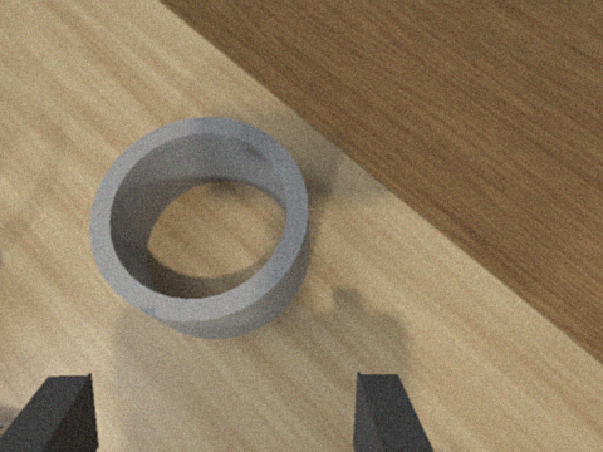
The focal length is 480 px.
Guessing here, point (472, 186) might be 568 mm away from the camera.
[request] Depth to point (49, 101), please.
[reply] 285 mm.
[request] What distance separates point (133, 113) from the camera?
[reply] 280 mm.
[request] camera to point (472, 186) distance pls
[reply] 920 mm.
